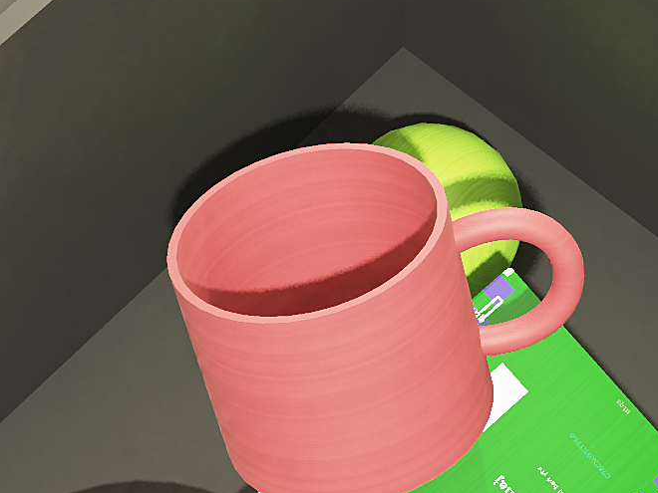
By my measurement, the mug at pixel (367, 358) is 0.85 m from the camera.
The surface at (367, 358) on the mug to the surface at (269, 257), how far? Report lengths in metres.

0.086 m

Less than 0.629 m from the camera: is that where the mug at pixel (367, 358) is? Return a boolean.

false

